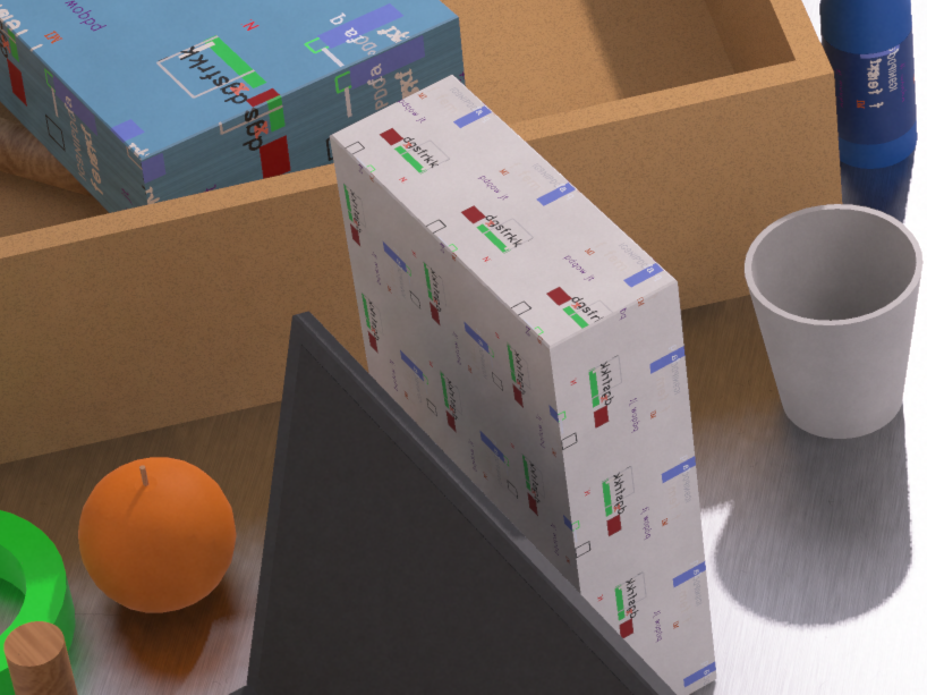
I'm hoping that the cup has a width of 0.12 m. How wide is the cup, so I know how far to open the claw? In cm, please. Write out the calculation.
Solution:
Distance ≈ 192.6 cm
Endpoints: (755, 308), (913, 332)
Apparent span = √((913 − 755)² + (332 − 308)²) = 160 px
Focal length ≈ 4460 px
True span = distance × apparent span / focal length = 192.6 × 160 / 4460 = 6.9 cm
